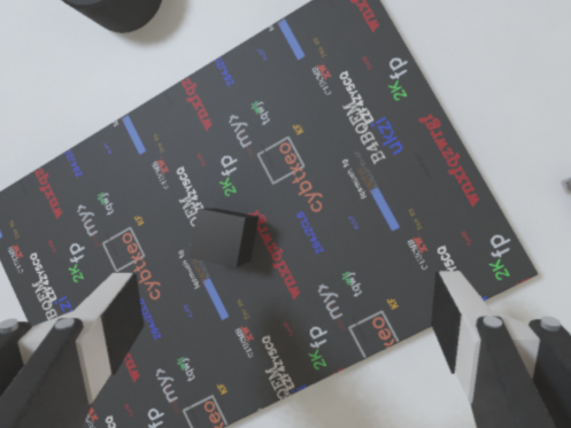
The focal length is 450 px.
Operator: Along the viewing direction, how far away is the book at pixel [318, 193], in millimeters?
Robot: 210 mm.
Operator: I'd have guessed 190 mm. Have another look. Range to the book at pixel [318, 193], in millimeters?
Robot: The book at pixel [318, 193] sits about 210 mm away.
